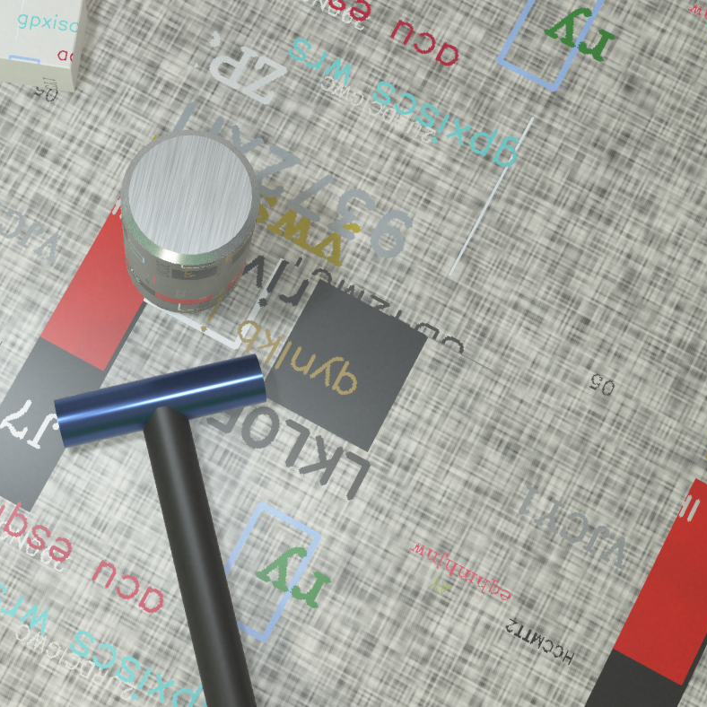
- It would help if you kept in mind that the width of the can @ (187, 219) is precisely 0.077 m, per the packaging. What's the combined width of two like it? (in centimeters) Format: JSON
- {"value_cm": 15.4}
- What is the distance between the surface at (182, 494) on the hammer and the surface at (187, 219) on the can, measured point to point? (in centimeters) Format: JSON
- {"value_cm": 19}
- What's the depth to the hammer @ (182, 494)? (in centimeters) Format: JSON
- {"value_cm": 93.9}
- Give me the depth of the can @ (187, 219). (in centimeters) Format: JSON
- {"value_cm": 84.8}
